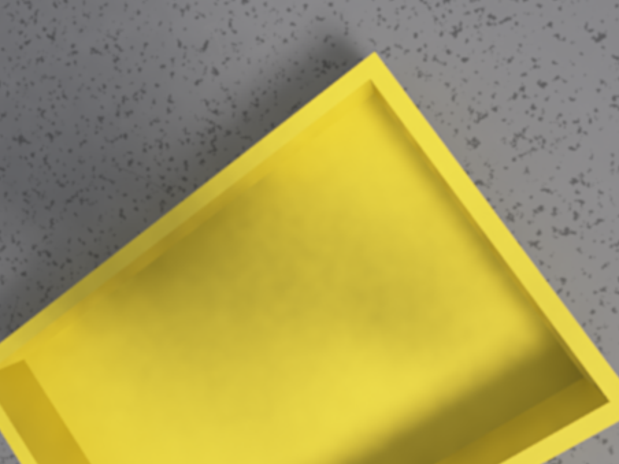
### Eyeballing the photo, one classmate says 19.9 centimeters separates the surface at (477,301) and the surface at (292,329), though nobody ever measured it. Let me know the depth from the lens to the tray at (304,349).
19.3 centimeters

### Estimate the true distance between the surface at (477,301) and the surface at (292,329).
6.3 centimeters

